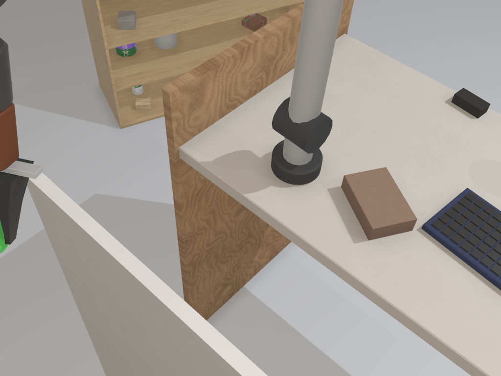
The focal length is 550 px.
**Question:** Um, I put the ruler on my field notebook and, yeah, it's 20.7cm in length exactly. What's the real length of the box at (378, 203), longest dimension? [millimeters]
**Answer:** about 124 millimeters

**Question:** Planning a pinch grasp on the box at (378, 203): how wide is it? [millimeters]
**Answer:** about 88 millimeters

